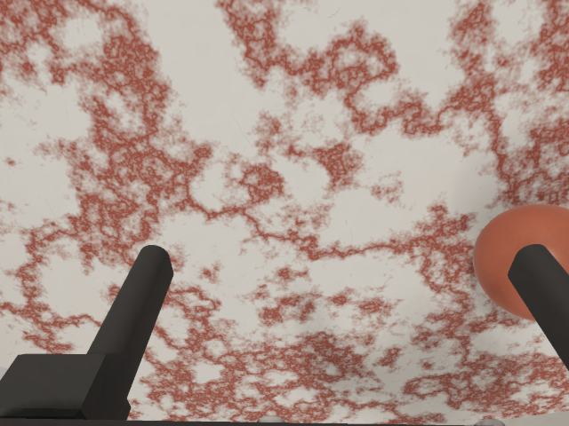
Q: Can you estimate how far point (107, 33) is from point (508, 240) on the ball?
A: 9.1 inches.
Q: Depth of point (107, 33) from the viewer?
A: 7.2 inches.
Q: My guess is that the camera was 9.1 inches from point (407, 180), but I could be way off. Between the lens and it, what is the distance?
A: 8.8 inches.
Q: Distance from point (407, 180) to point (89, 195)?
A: 7.7 inches.
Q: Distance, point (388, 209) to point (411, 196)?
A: 0.6 inches.
